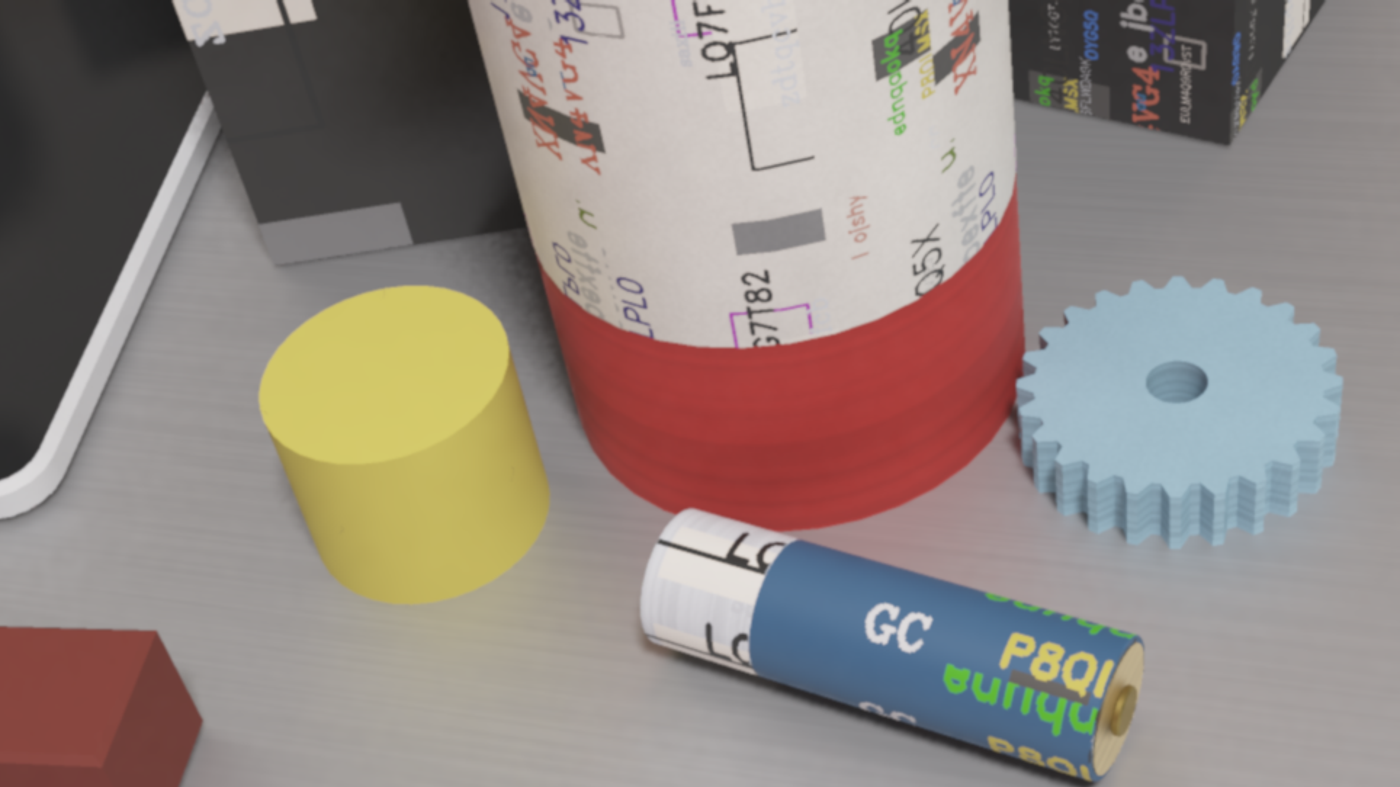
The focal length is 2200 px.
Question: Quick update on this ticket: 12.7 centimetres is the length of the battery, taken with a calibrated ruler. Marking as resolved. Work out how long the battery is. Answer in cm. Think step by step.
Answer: Physical span ≈ 12.7 cm (from the question)
Answer: 12.7 cm
